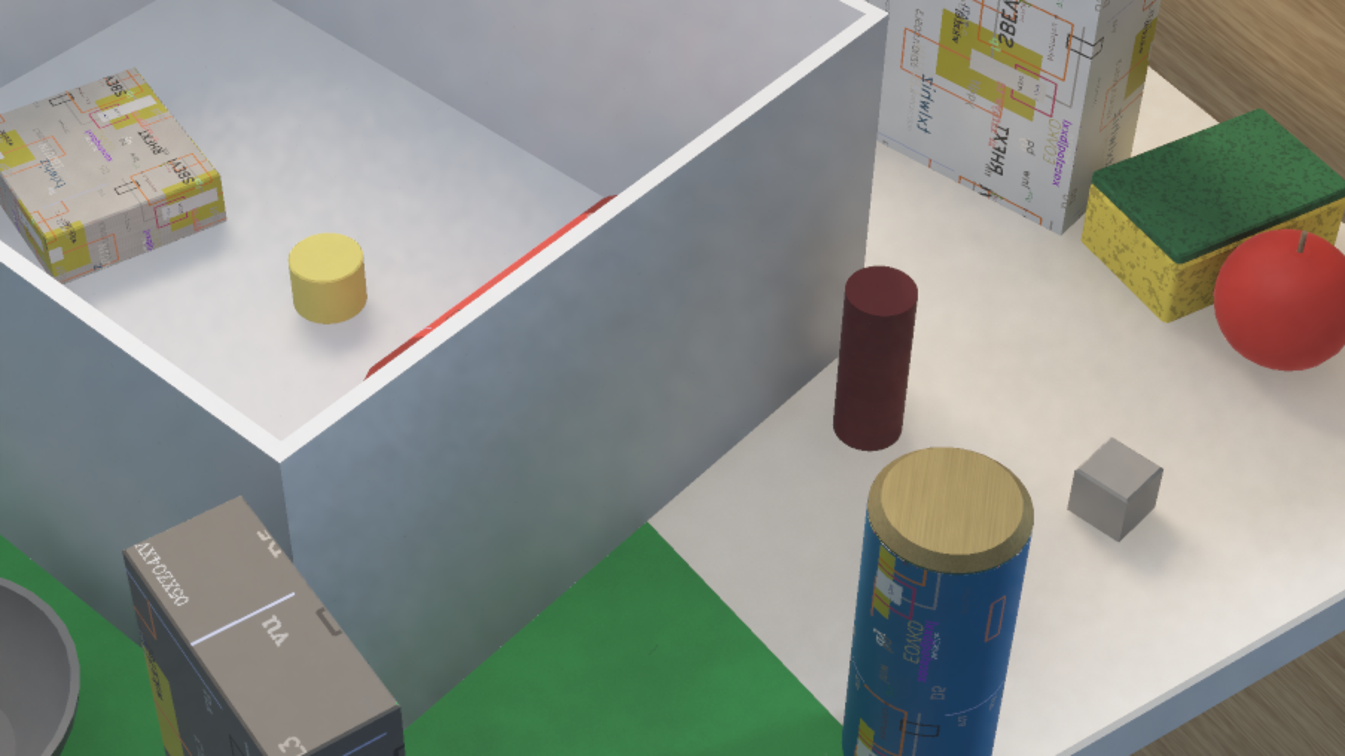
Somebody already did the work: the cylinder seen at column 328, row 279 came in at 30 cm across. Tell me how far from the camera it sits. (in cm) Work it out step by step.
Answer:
30 cm can't be right, so I'll go by the picture.
True span ≈ 3.0 cm
Endpoints: (290, 282), (363, 275)
Apparent span = √((363 − 290)² + (282 − 275)²) = 73 px
Focal length ≈ 2370 px
Depth = focal length × true span / apparent span = 2370 × 3.0 / 73 = 97.4 cm
